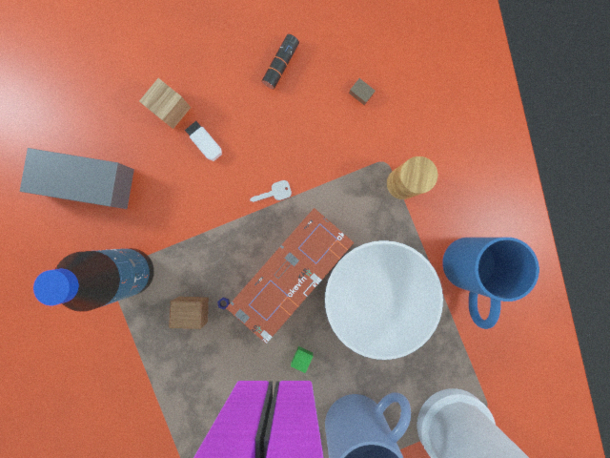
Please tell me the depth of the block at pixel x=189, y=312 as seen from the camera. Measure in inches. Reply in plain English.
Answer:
16.6 inches.
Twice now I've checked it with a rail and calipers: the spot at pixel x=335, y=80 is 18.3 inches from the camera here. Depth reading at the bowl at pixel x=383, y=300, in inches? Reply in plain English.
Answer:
17.9 inches from the camera.
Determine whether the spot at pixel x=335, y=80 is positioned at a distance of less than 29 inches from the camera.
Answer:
Yes.
